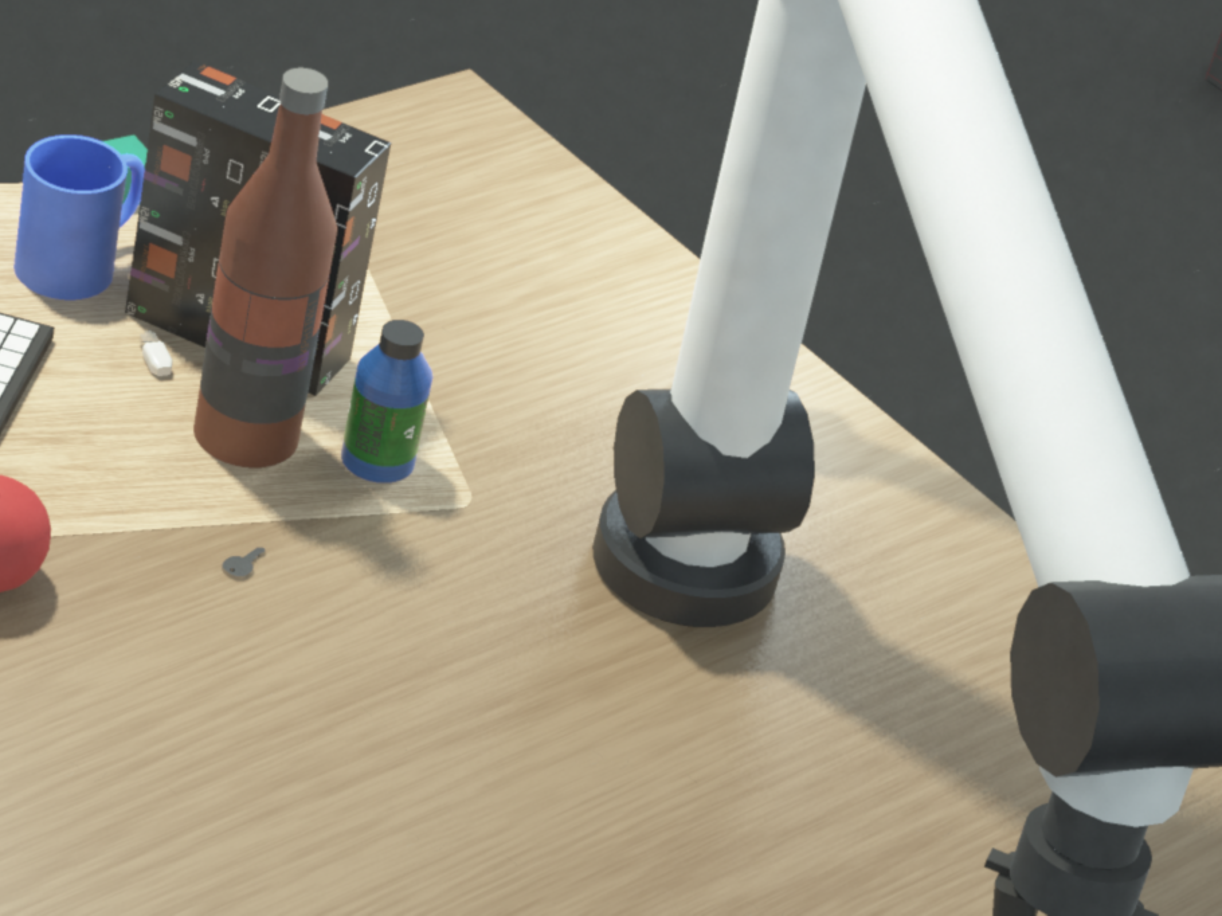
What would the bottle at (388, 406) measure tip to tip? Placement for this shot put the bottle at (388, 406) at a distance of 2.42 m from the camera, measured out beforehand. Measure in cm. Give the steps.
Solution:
Depth: about 242.0 cm, as given
Endpoints: (373, 481), (405, 319)
Span in pixels = sqrt((405 - 373)^2 + (481 - 319)^2) = 165 px
Focal length: about 3380 px
True span = depth * span in pixels / focal length = 242.0 * 165 / 3380 = 11.8 cm
